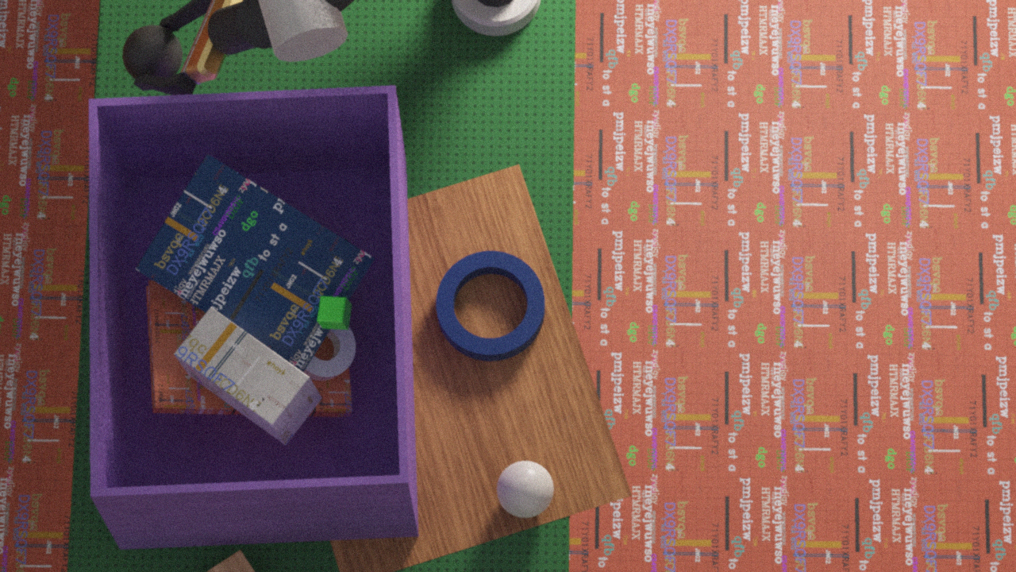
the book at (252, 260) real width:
0.17 m
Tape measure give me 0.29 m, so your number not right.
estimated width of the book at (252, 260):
0.29 m
